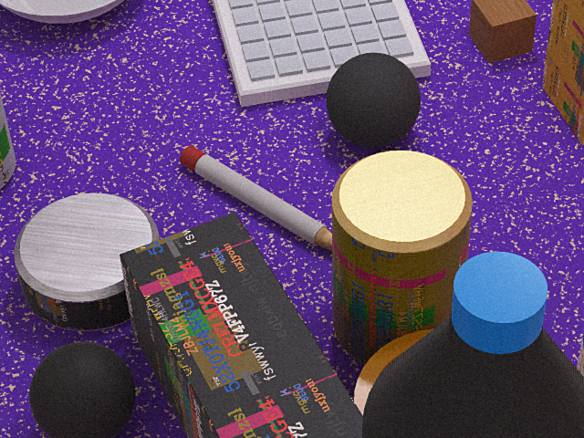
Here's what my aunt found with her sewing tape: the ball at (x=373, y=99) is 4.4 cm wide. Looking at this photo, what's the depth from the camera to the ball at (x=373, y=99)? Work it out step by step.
True span = 4.4 cm (from the question)
Edges: (326, 100), (420, 100)
Span in the image = 420 - 326 = 94 px
Focal length ≈ 1490 px
Distance = focal length · true span / span in the image = 1490 · 4.4 / 94 = 69.7 cm
